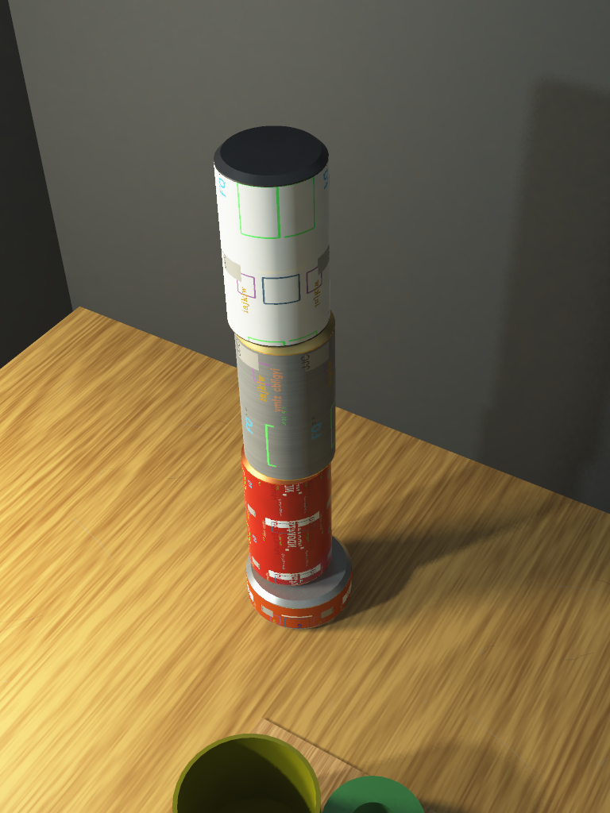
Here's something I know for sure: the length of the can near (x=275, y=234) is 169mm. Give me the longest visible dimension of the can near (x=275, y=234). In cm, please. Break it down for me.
Actual size ≈ 16.9 cm, as given
There's nothing to calculate: the length is 16.9 cm.
